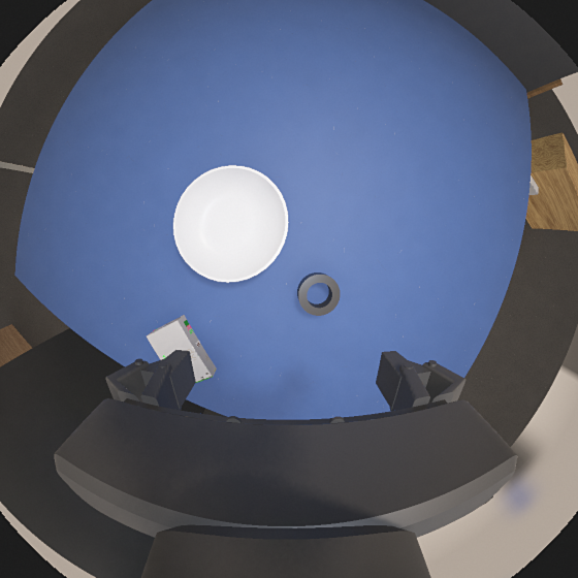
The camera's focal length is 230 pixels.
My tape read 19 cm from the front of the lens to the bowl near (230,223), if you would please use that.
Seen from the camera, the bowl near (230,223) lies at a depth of 19 cm.
